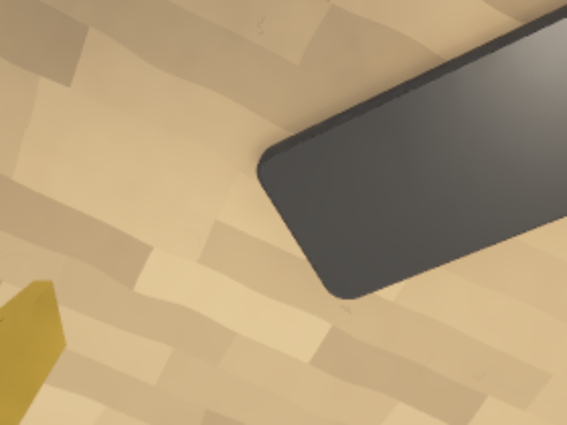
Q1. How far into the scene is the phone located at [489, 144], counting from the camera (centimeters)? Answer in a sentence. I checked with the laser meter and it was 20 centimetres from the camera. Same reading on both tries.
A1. In camera coordinates, the phone located at [489, 144] has a depth of 20 centimetres.

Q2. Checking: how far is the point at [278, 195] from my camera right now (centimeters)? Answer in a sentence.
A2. In camera coordinates, the point at [278, 195] has a depth of 22.1 centimetres.

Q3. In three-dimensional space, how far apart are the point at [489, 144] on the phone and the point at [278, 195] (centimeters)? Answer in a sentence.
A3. The vector from the point at [489, 144] on the phone to the point at [278, 195] has a length of 7.5 centimetres.

